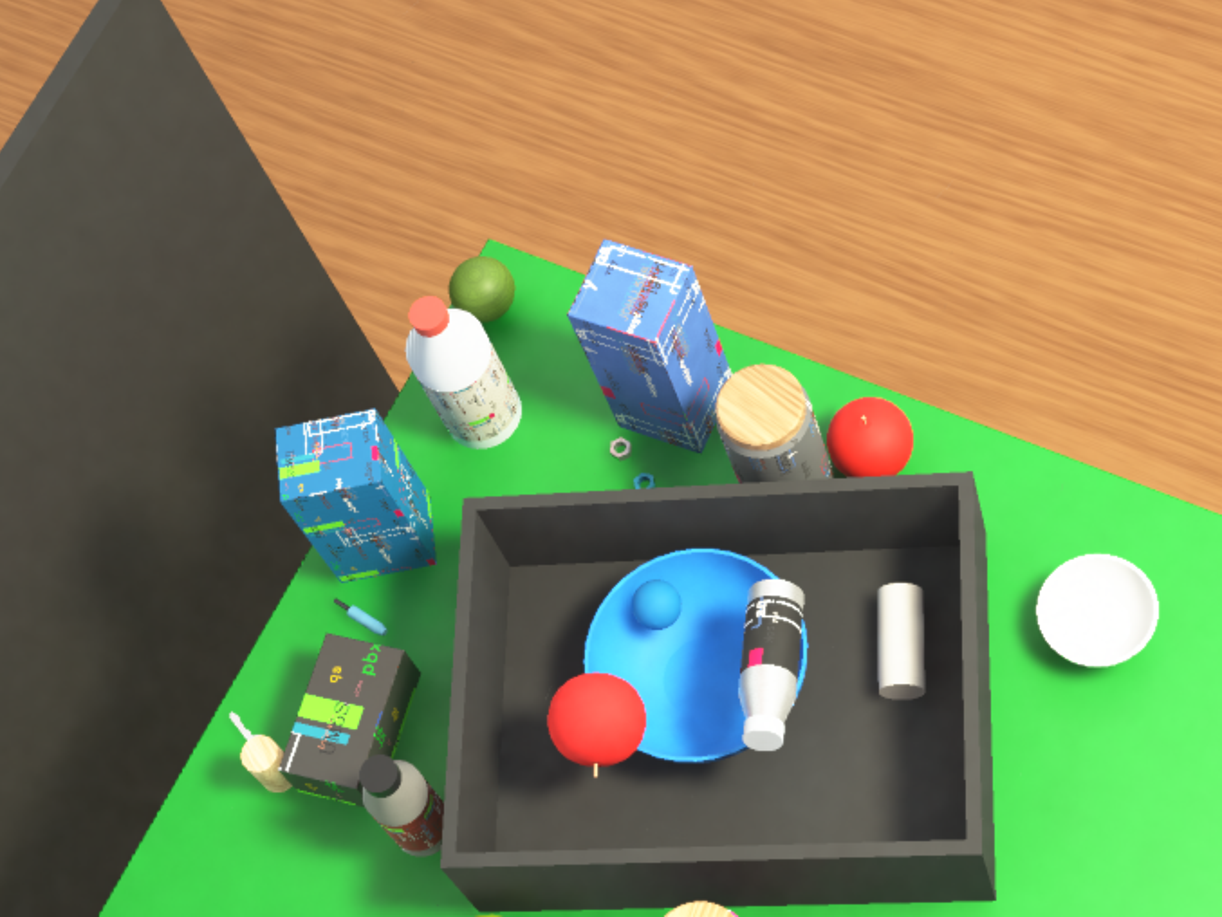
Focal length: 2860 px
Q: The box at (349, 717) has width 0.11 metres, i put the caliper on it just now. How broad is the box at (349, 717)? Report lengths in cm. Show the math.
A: Actual size ≈ 11.0 cm, as given
No estimate is needed, so the answer is 11.0 cm.
